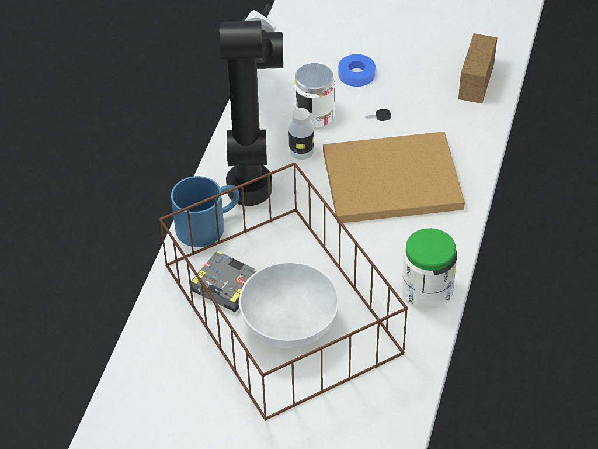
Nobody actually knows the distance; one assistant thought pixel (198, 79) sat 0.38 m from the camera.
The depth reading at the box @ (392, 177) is 2.38 m.
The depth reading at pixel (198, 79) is 3.48 m.
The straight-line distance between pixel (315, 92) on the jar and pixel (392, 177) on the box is 0.21 m.
